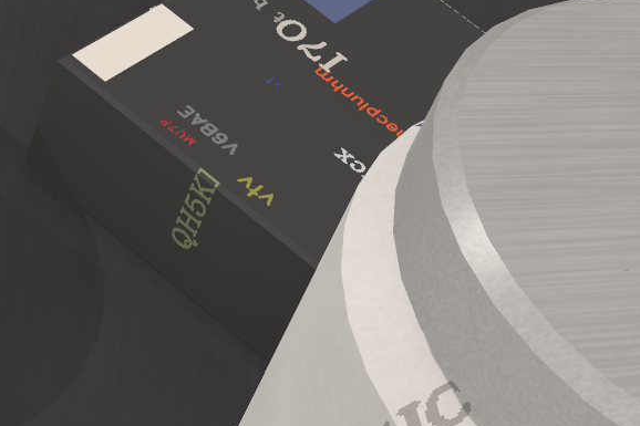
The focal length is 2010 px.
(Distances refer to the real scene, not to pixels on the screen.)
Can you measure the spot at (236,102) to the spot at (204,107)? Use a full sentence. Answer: The Euclidean distance from the spot at (236,102) to the spot at (204,107) measures 6 mm.
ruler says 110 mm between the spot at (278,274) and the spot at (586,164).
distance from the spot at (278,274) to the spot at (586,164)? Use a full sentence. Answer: As the crow flies, the spot at (278,274) to the spot at (586,164) is 110 mm.
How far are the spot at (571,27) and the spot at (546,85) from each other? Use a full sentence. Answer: A string stretched from the spot at (571,27) to the spot at (546,85) would measure 11 mm.
